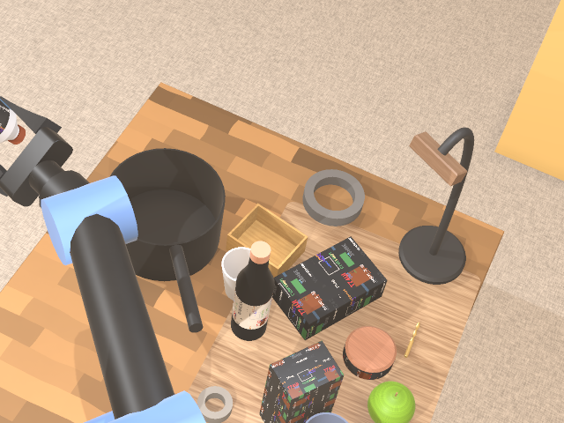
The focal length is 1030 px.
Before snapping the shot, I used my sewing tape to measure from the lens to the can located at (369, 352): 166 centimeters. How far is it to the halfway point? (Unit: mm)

830 millimetres

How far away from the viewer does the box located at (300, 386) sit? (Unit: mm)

1460 millimetres

